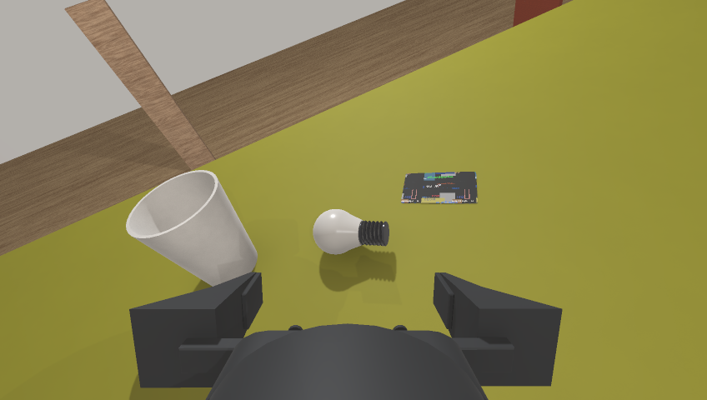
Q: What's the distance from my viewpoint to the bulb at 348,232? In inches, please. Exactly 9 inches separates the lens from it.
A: 9 inches
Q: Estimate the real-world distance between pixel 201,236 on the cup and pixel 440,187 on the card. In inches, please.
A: roughly 8 inches
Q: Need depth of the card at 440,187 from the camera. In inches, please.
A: roughly 11 inches
